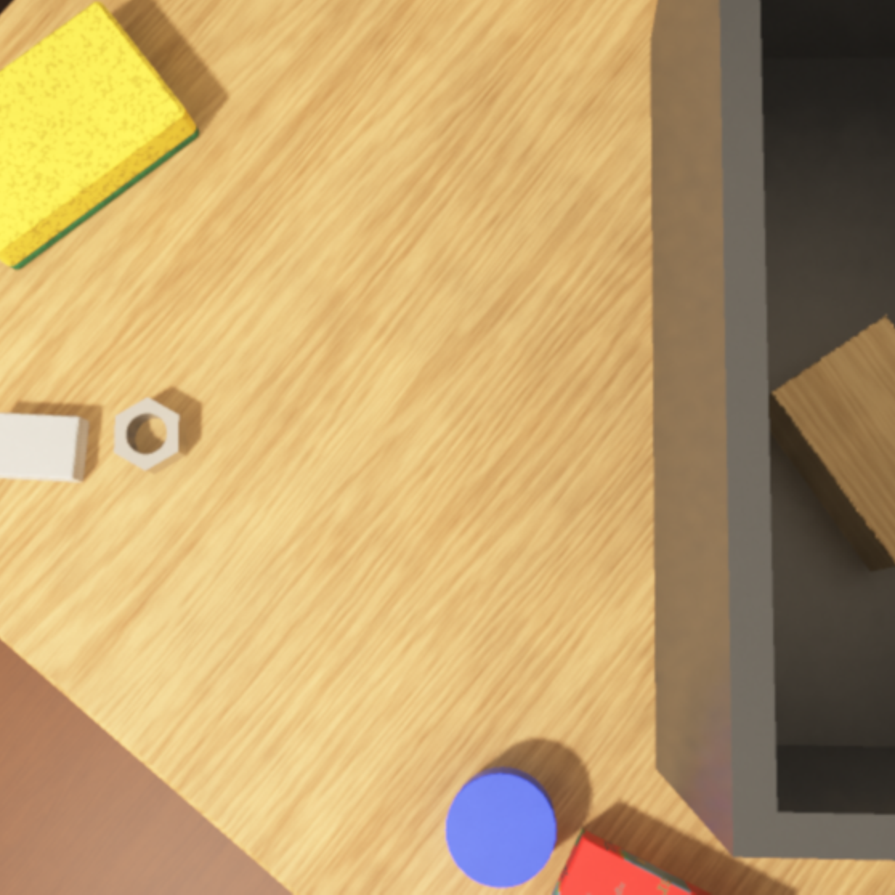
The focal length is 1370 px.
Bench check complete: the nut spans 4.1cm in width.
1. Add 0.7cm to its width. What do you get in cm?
4.8cm
